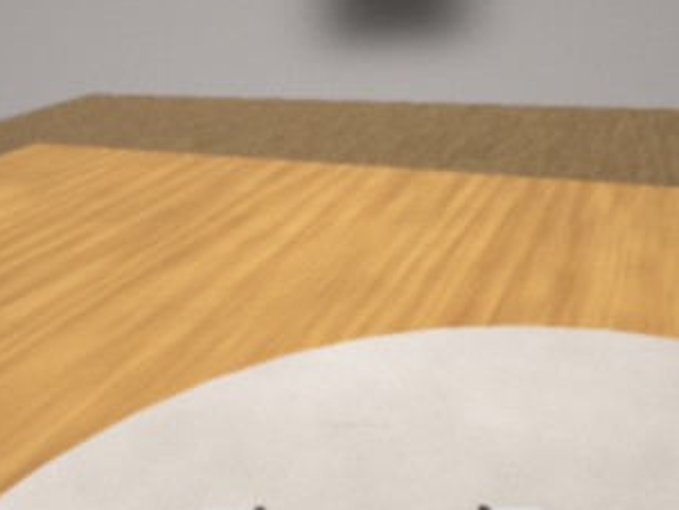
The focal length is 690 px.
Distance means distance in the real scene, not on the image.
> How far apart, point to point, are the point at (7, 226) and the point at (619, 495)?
Approximately 31 centimeters
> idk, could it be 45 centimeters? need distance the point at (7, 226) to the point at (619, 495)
Approximately 31 centimeters
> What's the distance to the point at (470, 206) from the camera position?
Approximately 34 centimeters
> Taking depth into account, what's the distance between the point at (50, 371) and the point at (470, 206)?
Approximately 20 centimeters
